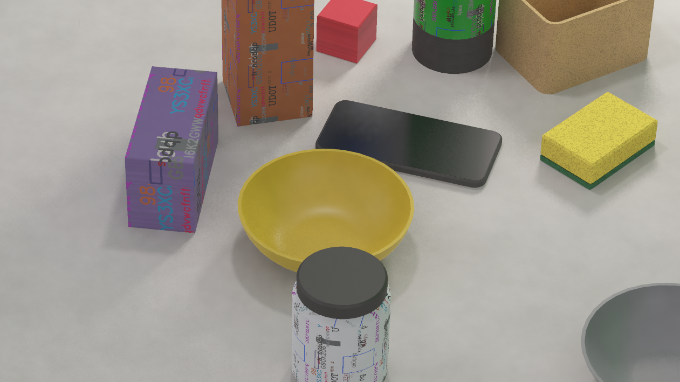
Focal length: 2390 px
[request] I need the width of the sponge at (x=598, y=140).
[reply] 0.07 meters
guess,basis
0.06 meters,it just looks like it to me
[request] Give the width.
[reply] 0.07 meters
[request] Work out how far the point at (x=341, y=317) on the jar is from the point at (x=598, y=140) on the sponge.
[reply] 0.38 meters
